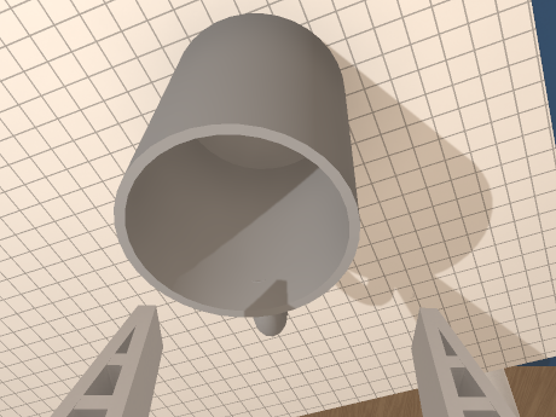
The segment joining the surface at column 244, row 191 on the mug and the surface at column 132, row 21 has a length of 8 centimetres.
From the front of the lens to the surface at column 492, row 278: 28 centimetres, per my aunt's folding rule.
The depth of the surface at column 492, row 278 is 28 centimetres.
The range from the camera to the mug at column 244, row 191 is 23 centimetres.
